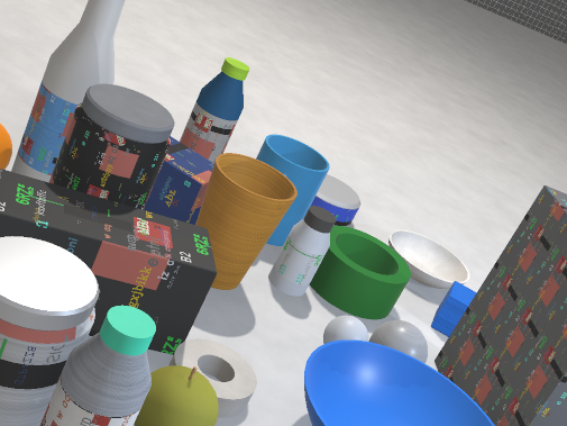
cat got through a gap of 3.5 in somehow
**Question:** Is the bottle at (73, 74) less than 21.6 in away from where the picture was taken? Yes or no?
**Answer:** No

